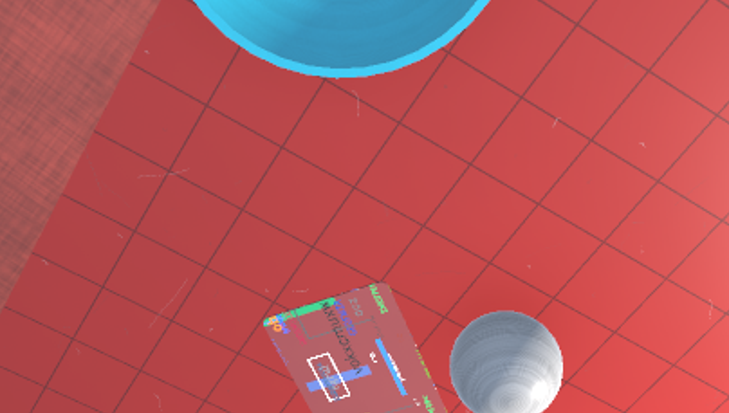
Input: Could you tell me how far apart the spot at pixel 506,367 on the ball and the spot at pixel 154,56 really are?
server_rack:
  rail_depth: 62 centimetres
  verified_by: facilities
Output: That's roughly 16.6 centimetres.
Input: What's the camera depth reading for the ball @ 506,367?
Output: The depth is 34.5 centimetres.
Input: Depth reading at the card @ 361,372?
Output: Maybe 39.5 centimetres.
